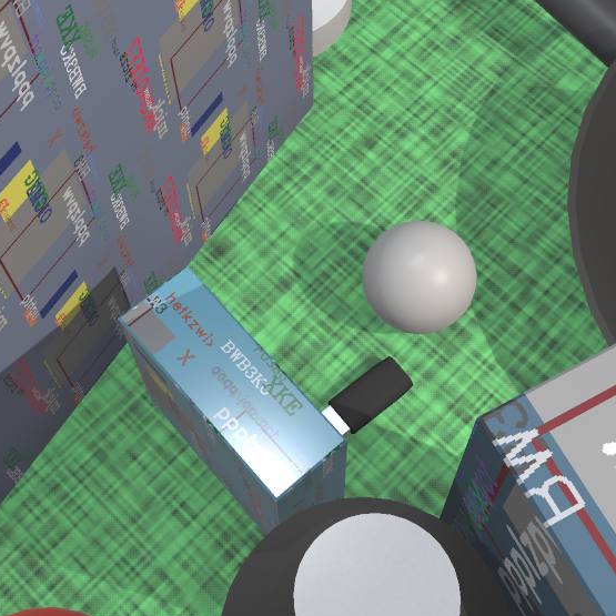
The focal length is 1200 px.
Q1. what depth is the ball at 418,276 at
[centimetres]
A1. about 43.3 cm

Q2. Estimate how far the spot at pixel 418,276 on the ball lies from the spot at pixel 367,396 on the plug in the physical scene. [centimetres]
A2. about 5 cm

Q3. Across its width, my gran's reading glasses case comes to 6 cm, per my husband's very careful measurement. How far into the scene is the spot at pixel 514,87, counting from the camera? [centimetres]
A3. about 51.1 cm

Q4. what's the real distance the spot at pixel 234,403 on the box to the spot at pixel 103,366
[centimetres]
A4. about 10.6 cm

